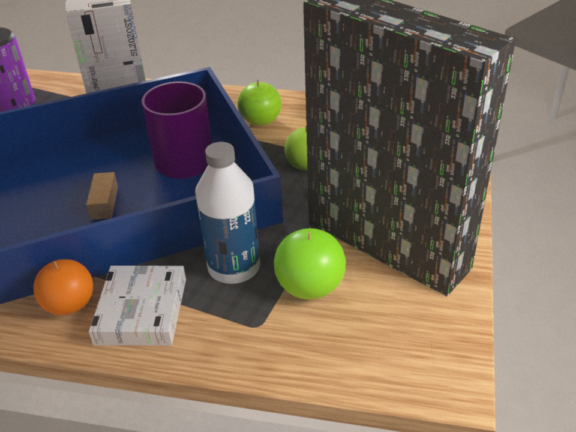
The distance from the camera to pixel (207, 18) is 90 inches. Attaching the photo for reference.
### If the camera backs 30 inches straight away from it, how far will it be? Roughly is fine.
Going by the figure you gave, it's 120 inches.

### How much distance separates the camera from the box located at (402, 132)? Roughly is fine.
It's 20 inches away.

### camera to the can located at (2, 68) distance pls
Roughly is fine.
30 inches.

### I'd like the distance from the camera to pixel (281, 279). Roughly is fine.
The camera is 22 inches from pixel (281, 279).

